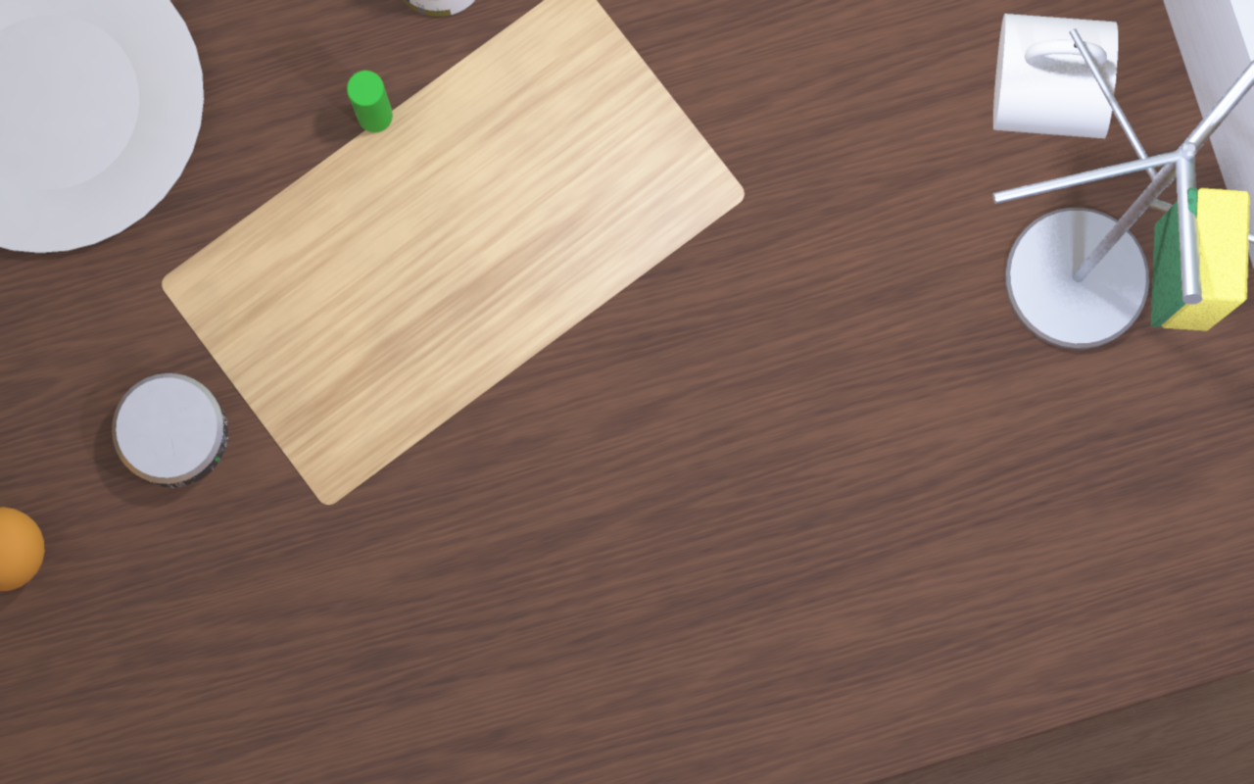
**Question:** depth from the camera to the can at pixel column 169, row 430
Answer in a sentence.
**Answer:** The can at pixel column 169, row 430 sits 2.03 m from the camera.

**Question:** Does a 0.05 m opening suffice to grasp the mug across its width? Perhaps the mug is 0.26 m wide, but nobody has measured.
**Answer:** no

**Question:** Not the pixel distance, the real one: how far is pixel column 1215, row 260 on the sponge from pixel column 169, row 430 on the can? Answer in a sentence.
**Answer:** The 3D distance between pixel column 1215, row 260 on the sponge and pixel column 169, row 430 on the can comes to 0.82 m.

